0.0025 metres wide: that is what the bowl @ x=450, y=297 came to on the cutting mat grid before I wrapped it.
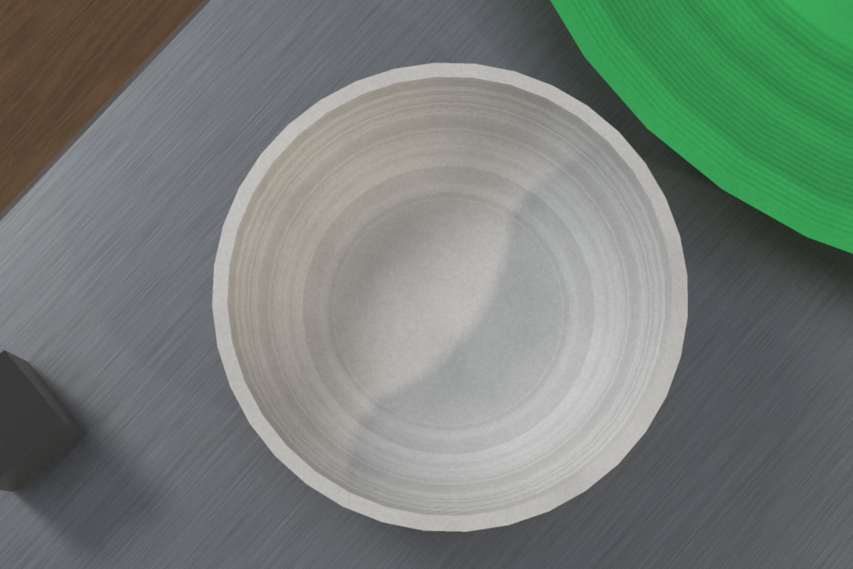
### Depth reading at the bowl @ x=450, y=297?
roughly 0.336 metres

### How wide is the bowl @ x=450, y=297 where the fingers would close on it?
About 0.094 metres, going by the photo. Is 0.0025 metres a typo?

